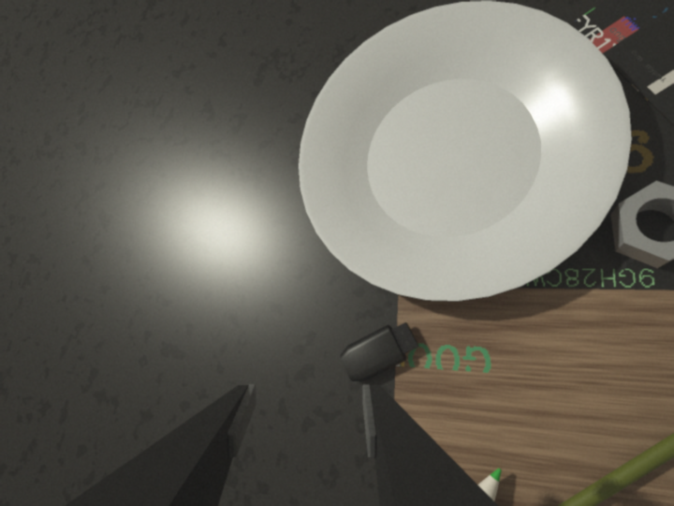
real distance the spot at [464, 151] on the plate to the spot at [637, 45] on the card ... 10.1 cm
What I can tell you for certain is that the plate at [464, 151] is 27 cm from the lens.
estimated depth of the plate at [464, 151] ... 27 cm
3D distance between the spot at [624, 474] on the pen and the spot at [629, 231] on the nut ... 11.1 cm
